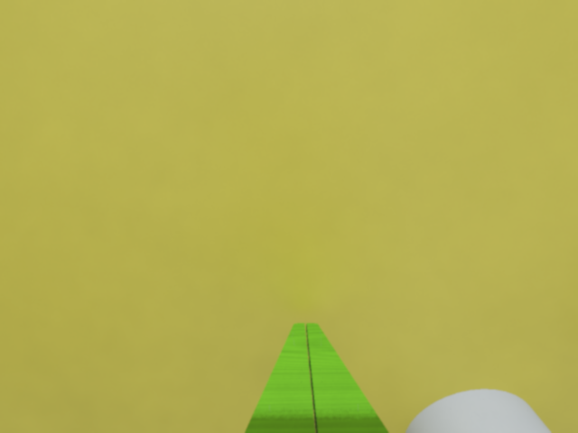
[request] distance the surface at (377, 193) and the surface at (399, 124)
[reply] Approx. 2.7 centimeters.
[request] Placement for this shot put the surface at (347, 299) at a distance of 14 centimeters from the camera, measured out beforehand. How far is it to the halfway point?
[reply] 7 centimeters.
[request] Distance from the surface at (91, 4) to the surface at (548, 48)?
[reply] Approx. 15.7 centimeters.
